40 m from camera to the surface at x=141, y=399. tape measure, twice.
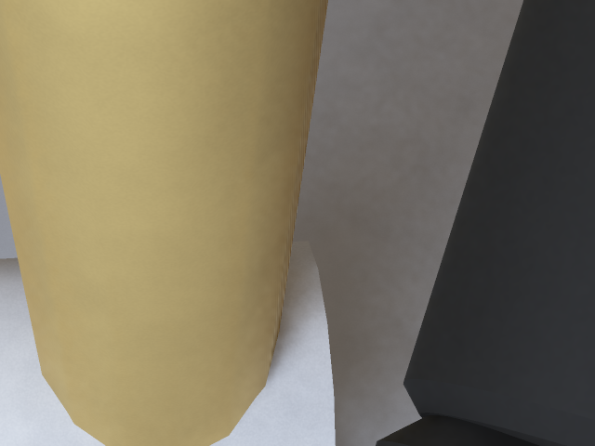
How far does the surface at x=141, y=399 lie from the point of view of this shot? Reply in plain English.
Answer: Roughly 40cm. The 40 m figure must have the wrong number or unit.
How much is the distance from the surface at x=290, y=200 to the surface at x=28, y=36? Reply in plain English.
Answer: 10cm or so.
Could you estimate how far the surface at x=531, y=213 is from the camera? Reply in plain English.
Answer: Looks like 15cm.
